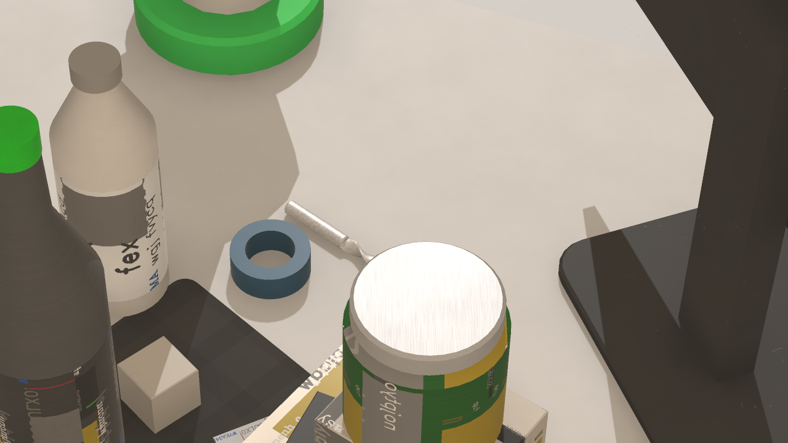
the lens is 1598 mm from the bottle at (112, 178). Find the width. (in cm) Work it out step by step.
Depth = 159.8 cm (as stated)
Edges: (56, 185), (159, 172)
Size in the image = √((159 − 56)² + (185 − 172)²) = 104 px
Focal length ≈ 2200 px
Physical size = depth × size in the image ÷ focal length = 159.8 × 104 ÷ 2200 = 7.6 cm
